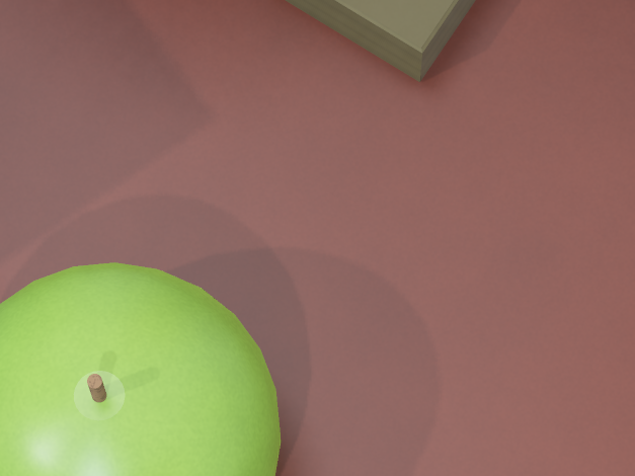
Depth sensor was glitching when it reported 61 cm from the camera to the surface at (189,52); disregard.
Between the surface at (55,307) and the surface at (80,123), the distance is 7.1 cm.
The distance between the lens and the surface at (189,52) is 56.8 cm.
